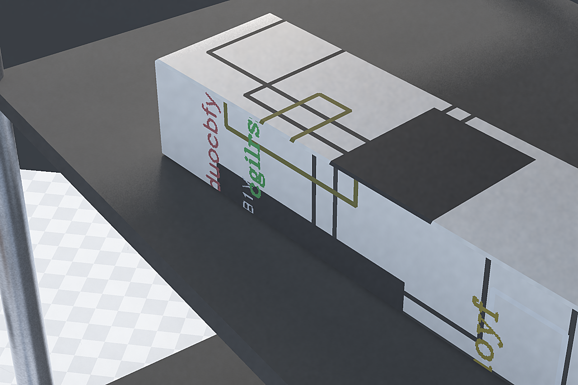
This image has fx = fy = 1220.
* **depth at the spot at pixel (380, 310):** 35 cm.
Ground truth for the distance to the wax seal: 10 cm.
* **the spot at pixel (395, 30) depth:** 49 cm.
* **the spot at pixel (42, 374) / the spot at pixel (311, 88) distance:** 23 cm.
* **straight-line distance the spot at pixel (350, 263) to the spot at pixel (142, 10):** 56 cm.
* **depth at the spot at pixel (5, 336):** 62 cm.
